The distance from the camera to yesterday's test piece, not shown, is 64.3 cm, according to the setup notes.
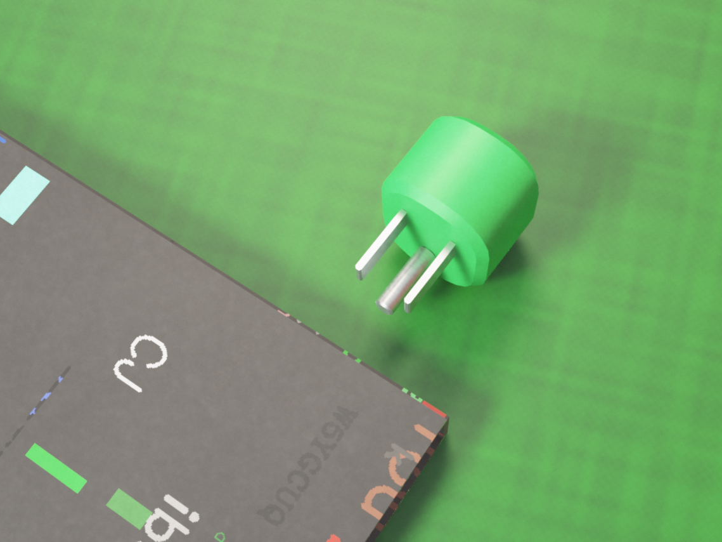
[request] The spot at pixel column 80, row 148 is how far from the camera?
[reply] 29.2 cm.
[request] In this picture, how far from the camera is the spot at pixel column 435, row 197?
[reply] 24.3 cm.
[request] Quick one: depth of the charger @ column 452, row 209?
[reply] 24.2 cm.
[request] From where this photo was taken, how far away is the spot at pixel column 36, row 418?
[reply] 25.1 cm.
